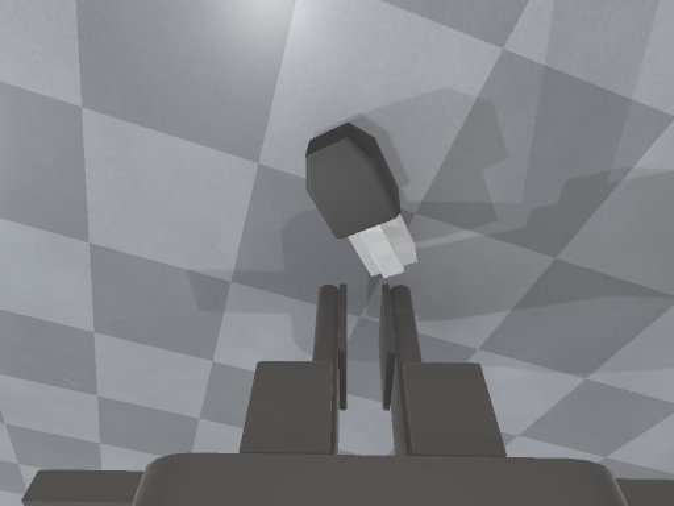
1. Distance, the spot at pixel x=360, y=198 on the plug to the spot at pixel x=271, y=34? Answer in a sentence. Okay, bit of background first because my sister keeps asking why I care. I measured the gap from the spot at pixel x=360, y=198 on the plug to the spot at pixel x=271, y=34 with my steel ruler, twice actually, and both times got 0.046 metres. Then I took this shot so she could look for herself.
Between the spot at pixel x=360, y=198 on the plug and the spot at pixel x=271, y=34, the distance is 0.046 metres.
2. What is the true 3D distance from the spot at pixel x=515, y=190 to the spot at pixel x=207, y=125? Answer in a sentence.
A straight line from the spot at pixel x=515, y=190 to the spot at pixel x=207, y=125 would be 0.093 metres long.
